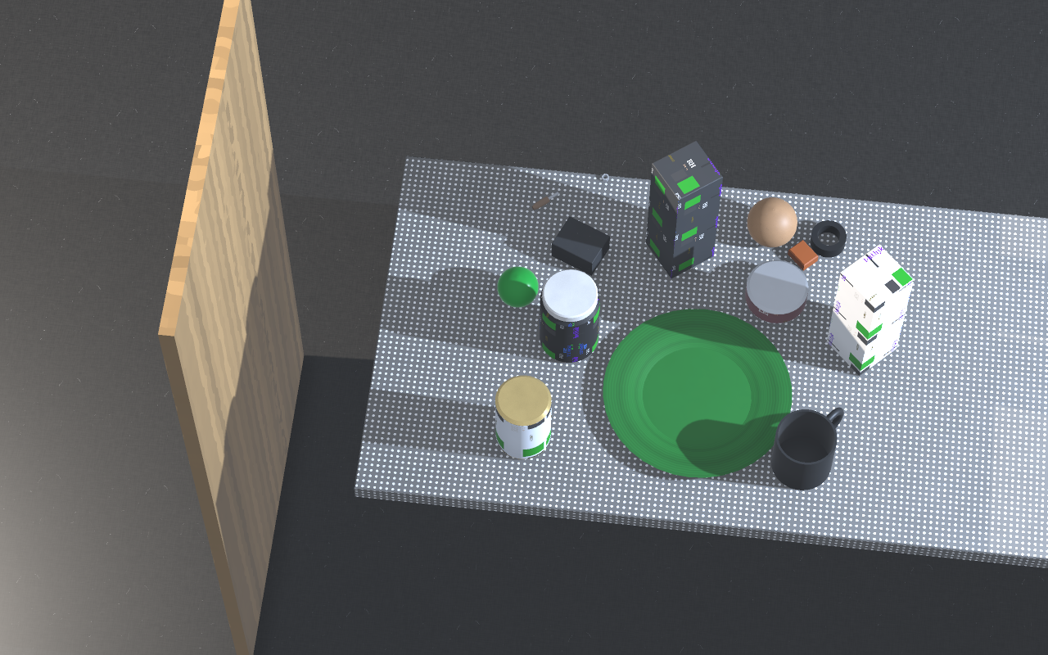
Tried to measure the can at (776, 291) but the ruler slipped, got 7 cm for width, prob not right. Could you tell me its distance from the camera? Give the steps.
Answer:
True span ~ 8.5 cm
Opposite edges: (745, 291), (807, 291)
Apparent span = 807 - 745 = 62 px
Focal length ~ 2810 px
Distance from the camera = focal length * true span / apparent span = 2810 * 8.5 / 62 = 385.2 cm
